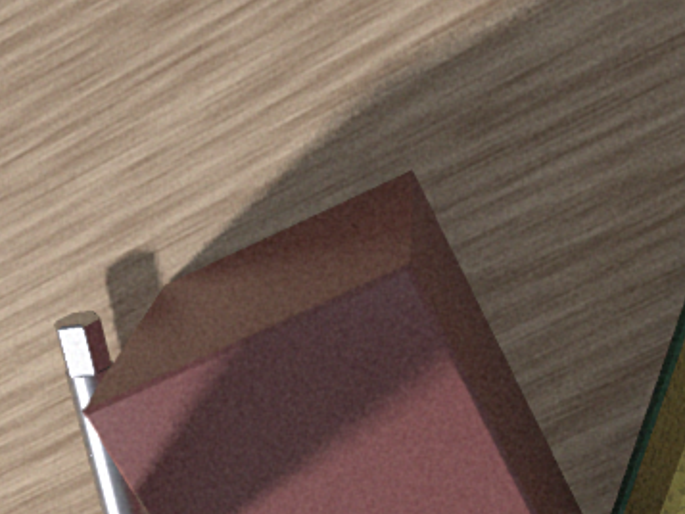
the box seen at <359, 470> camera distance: 15.4 centimeters
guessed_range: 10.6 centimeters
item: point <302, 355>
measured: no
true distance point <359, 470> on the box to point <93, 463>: 7 centimeters
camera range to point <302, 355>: 14.9 centimeters
